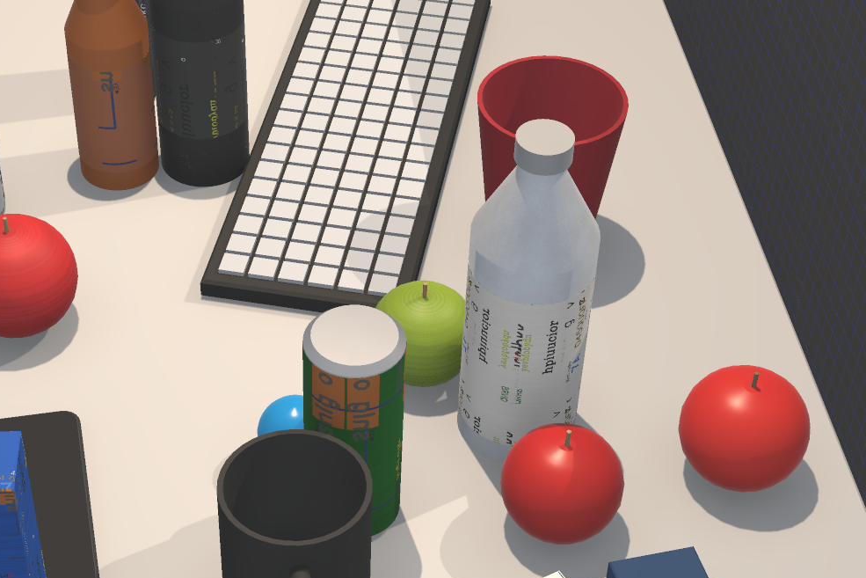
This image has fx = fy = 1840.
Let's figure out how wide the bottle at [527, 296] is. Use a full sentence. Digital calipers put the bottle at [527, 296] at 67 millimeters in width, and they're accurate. In reality, the bottle at [527, 296] is 67 millimeters wide.
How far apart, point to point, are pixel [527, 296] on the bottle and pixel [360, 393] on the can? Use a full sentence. Measured in 3D, the distance from pixel [527, 296] on the bottle to pixel [360, 393] on the can is 107 millimeters.
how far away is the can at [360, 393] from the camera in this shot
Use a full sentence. The depth at the can at [360, 393] is 925 millimeters.
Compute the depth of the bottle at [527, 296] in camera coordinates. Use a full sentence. The z-distance from the camera to the bottle at [527, 296] is 960 millimeters.
